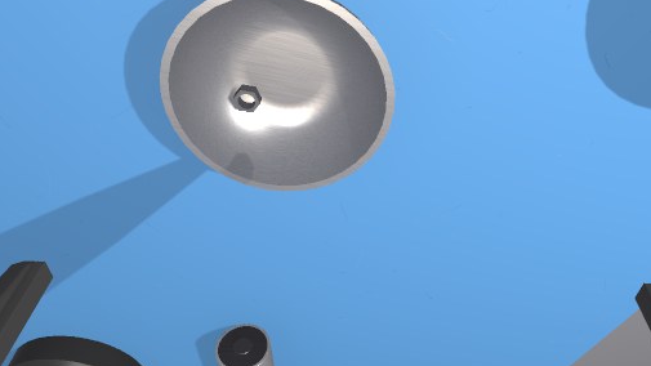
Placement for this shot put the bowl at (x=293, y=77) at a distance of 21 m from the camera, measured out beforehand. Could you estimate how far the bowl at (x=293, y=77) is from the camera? Roughly 21.1 cm. The 21 m figure must have the wrong number or unit.
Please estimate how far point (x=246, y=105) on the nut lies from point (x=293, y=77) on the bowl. 2.2 cm.
